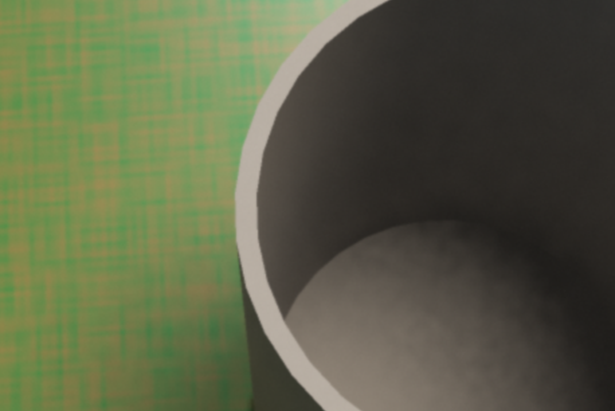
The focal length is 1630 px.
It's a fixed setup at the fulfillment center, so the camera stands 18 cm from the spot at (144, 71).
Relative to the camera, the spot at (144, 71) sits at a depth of 18 cm.
